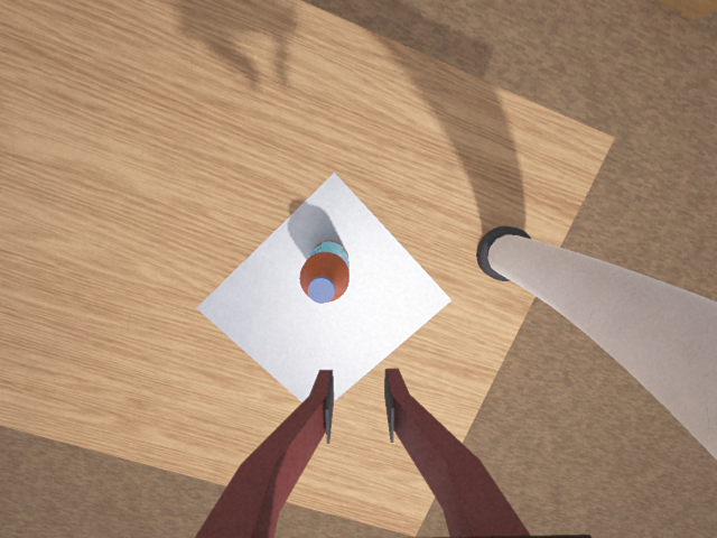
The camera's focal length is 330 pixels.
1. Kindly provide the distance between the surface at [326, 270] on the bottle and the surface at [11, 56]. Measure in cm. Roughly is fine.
55 centimeters
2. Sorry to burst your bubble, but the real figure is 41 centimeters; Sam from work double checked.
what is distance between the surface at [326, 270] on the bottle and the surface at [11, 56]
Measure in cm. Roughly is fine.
41 centimeters
